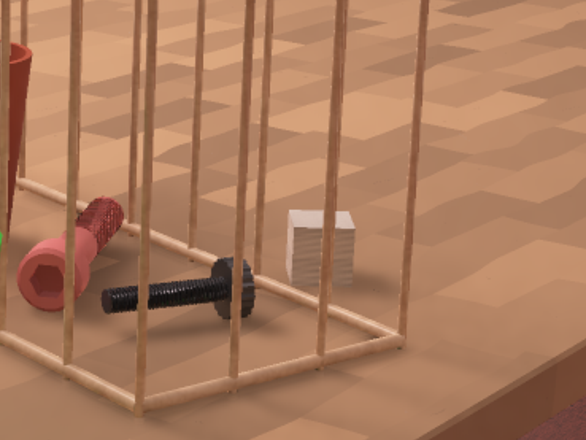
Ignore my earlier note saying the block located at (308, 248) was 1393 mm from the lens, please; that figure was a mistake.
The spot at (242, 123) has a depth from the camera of 864 mm.
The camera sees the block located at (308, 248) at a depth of 1035 mm.
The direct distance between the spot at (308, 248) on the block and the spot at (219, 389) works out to 161 mm.
